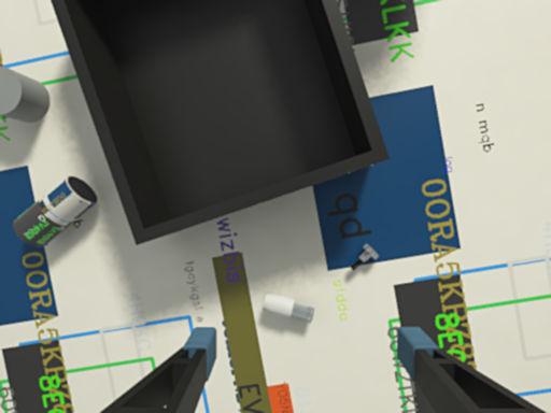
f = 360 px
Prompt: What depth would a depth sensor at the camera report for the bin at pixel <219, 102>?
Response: 25.3 cm.

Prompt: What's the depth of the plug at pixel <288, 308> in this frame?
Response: 24.5 cm.

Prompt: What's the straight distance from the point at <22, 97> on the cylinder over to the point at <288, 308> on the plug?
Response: 22.9 cm.

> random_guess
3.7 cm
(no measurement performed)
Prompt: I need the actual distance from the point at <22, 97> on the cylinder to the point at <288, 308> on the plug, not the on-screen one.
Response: 22.9 cm.

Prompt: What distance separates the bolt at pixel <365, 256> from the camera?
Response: 24.6 cm.

